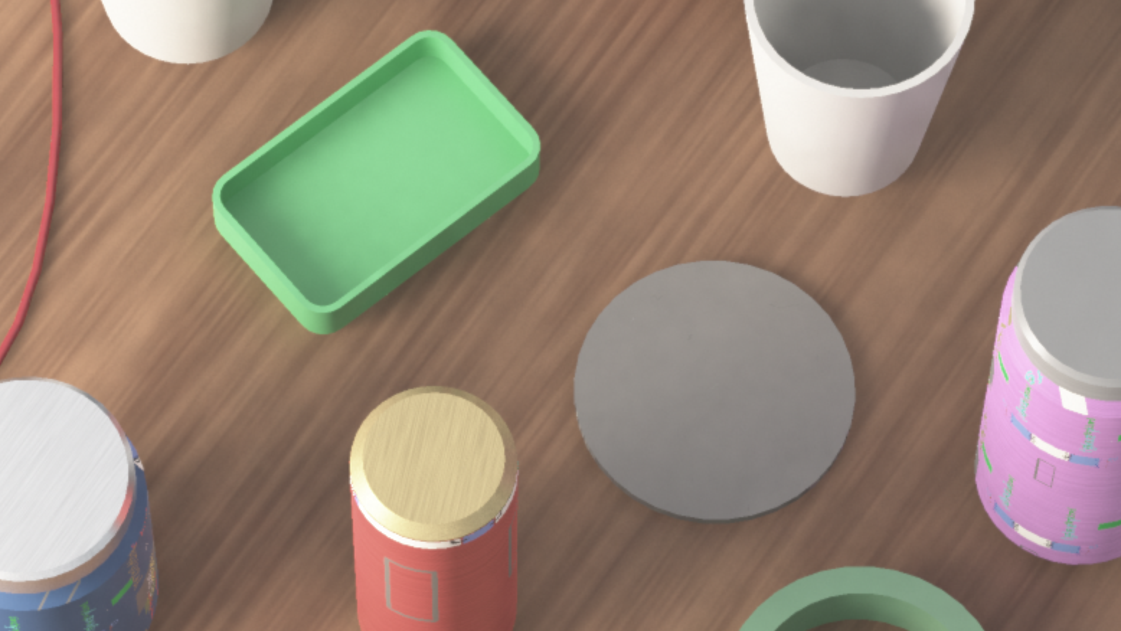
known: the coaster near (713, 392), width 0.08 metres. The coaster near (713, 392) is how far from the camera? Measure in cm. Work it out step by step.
True span ≈ 8.0 cm (as stated)
Endpoints: (575, 392), (853, 392)
Apparent span = 853 − 575 = 278 px
Focal length ≈ 6470 px
Distance = focal length × true span / apparent span = 6470 × 8.0 / 278 = 186.2 cm
